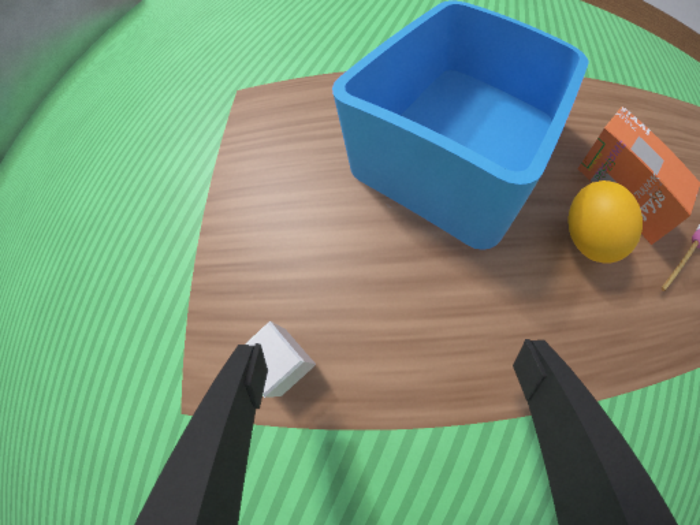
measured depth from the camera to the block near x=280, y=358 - 14 centimeters
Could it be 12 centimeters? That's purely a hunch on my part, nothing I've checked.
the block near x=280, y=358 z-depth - 14 centimeters
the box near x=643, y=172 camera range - 13 centimeters
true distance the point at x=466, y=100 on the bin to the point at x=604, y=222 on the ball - 13 centimeters
